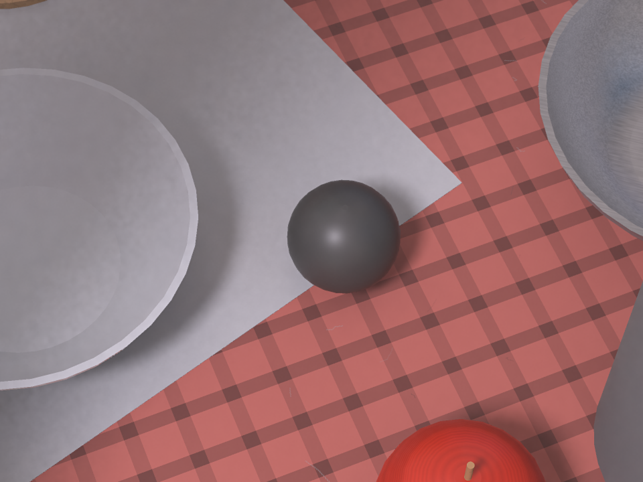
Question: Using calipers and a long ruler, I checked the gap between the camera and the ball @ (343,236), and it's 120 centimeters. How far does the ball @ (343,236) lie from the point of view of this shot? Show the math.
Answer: Depth ≈ 120.0 cm (from the question)
So the depth is 120.0 cm.
